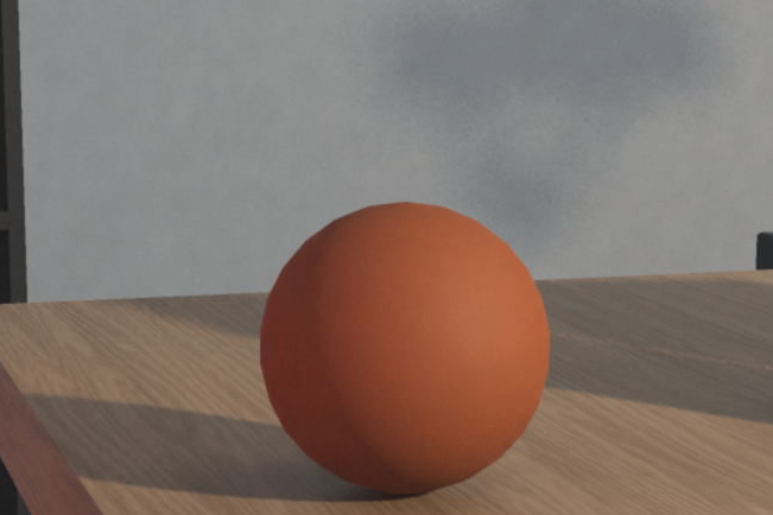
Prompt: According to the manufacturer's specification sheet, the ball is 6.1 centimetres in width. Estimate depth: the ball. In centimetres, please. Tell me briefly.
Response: 39.7 cm.

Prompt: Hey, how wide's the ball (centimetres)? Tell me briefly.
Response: 6.1 cm wide.

